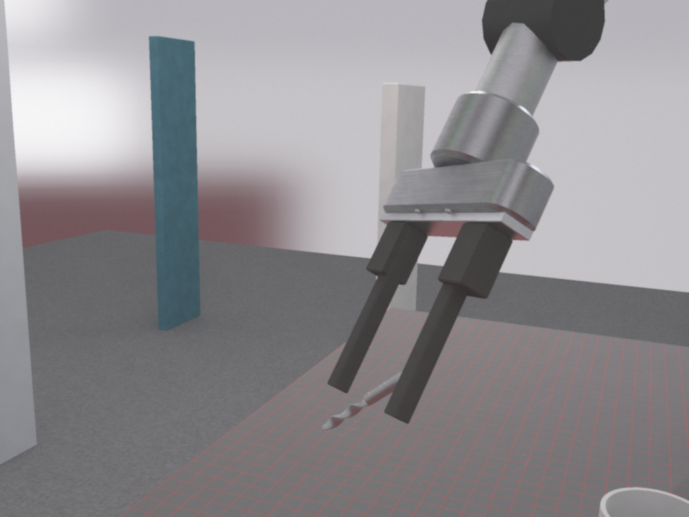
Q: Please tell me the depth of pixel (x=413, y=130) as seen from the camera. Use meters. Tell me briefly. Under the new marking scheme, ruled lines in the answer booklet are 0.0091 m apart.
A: The camera is separated from pixel (x=413, y=130) by 2.22 m.
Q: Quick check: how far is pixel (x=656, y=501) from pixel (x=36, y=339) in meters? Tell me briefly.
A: Going straight from pixel (x=656, y=501) to pixel (x=36, y=339) covers 3.48 m.
